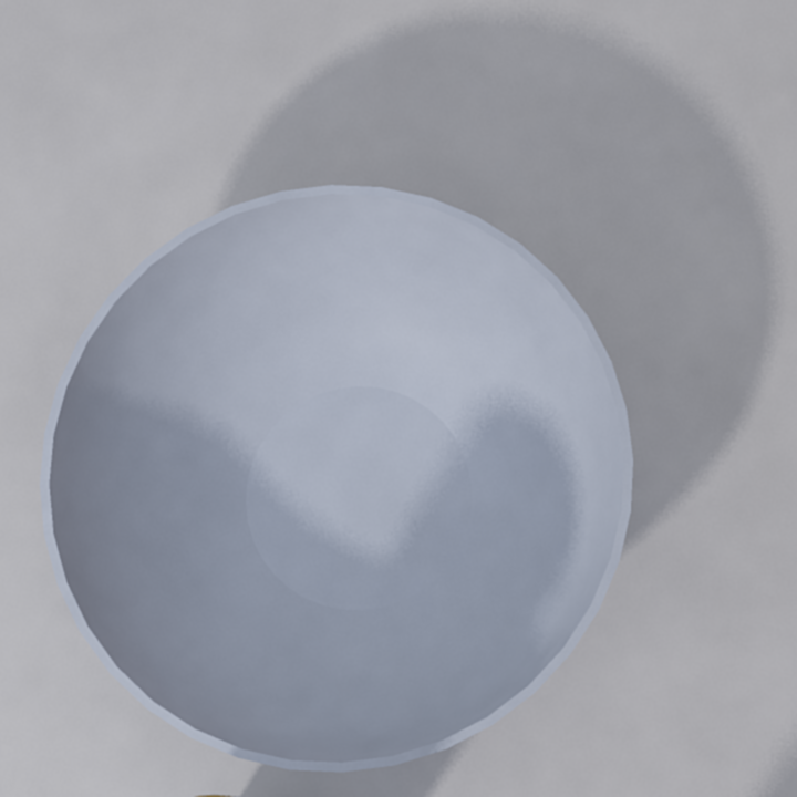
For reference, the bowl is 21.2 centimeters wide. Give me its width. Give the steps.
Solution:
Physical size ≈ 21.2 cm (from the question)
So the width is 21.2 cm.
